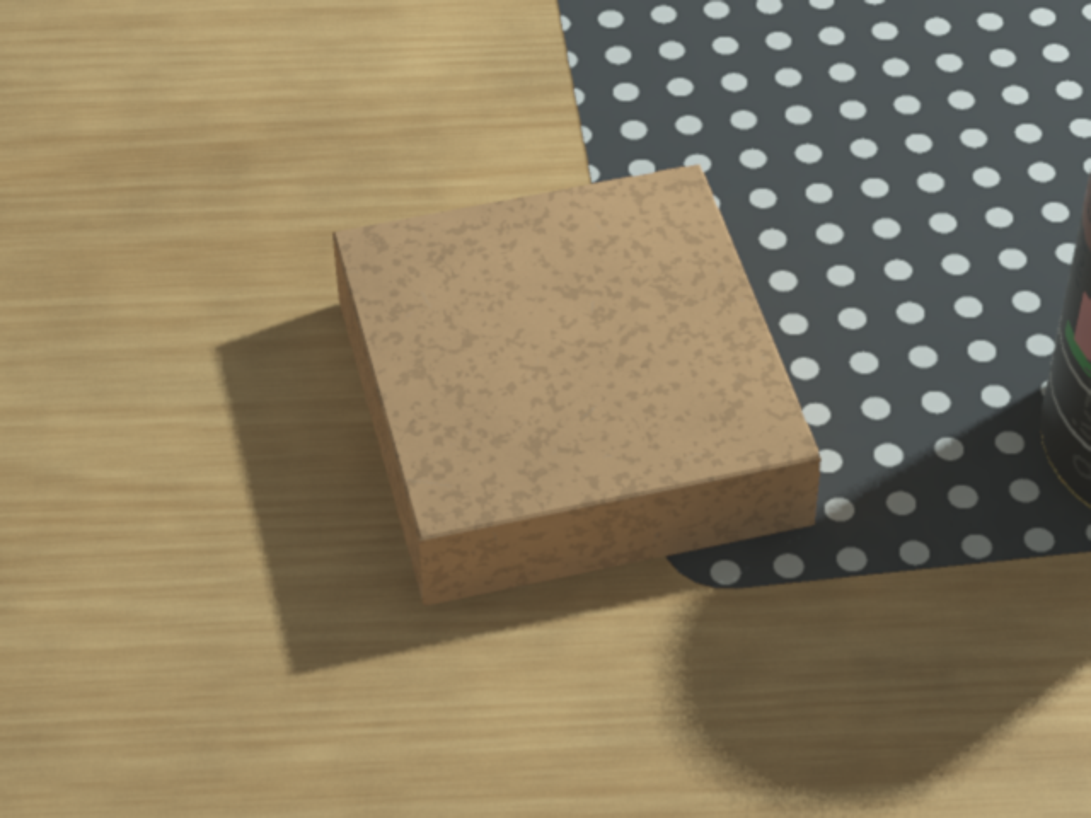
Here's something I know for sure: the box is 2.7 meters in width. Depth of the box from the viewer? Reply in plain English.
Roughly 0.743 meters from the viewpoint.
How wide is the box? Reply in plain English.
That 2.7 meters doesn't fit this picture. I'd estimate 0.113 meters.
